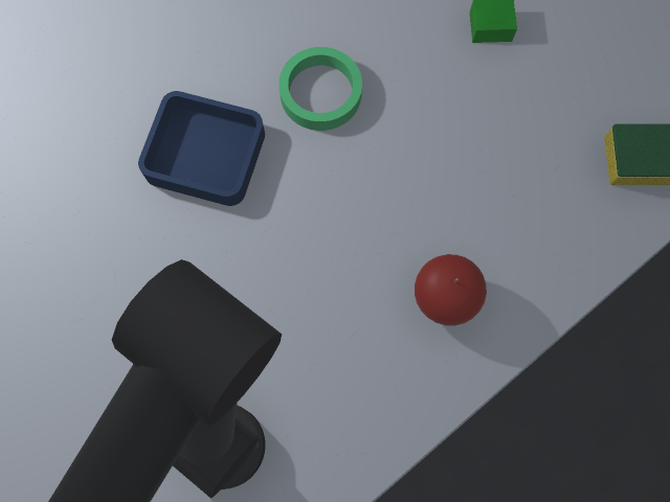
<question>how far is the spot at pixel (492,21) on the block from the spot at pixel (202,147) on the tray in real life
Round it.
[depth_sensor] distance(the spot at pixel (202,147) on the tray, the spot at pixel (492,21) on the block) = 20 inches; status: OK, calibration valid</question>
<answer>20 inches</answer>
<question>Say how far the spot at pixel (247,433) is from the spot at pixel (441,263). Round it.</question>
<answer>14 inches</answer>
